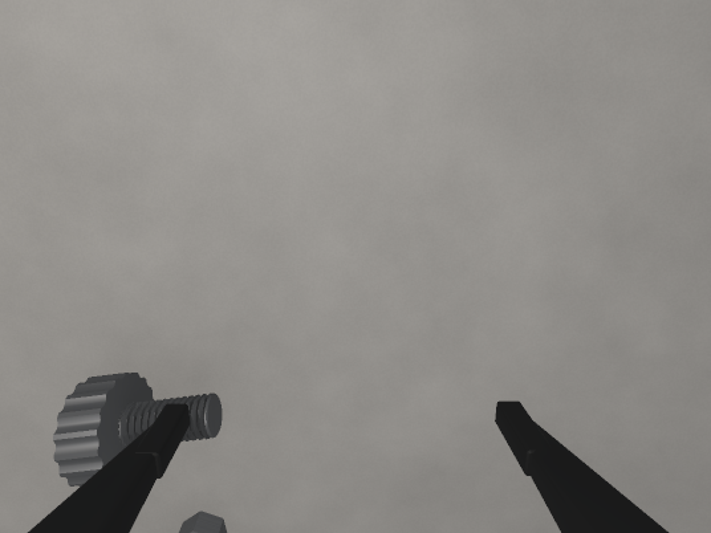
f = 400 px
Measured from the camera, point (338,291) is 15.7 centimeters away.
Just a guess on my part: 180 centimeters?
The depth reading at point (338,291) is 15.7 centimeters.
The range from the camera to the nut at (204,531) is 18.1 centimeters.
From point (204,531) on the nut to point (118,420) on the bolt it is 7.4 centimeters.
